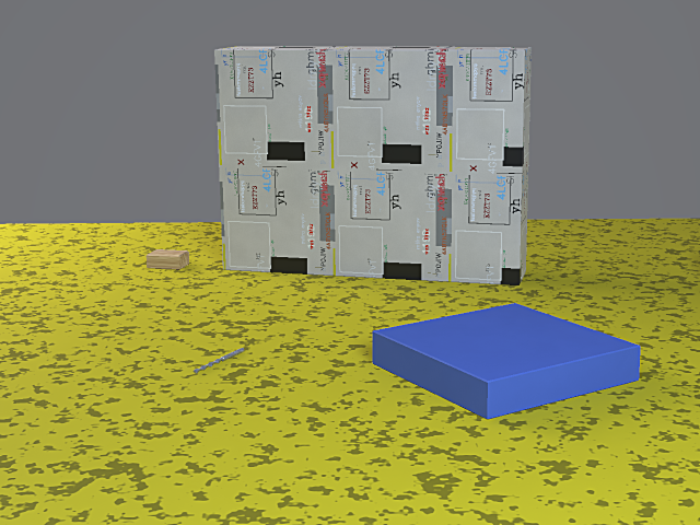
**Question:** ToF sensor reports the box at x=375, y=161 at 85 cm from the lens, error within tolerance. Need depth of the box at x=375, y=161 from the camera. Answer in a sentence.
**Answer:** That's 85 cm.

